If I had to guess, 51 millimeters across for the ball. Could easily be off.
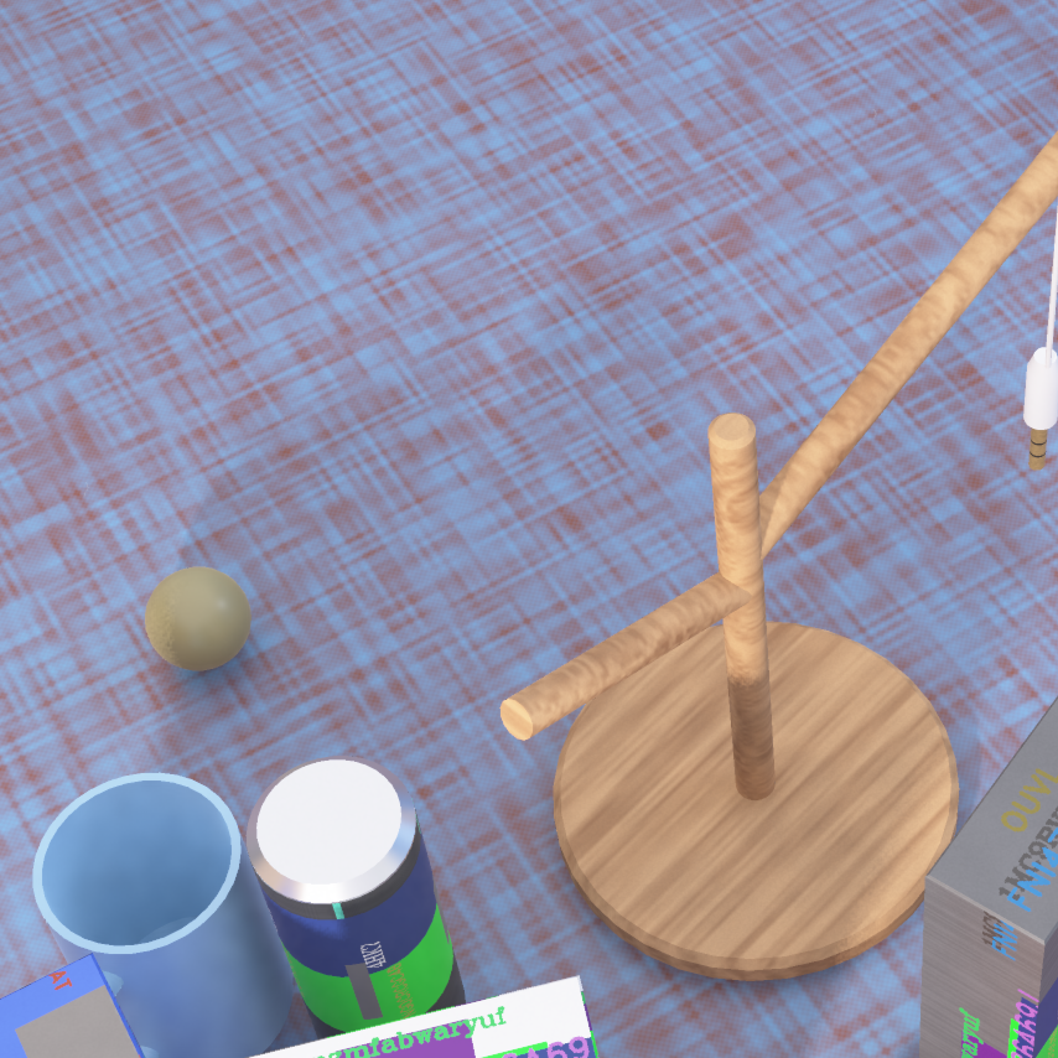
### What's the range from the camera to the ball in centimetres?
98.2cm

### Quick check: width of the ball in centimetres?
3.9cm

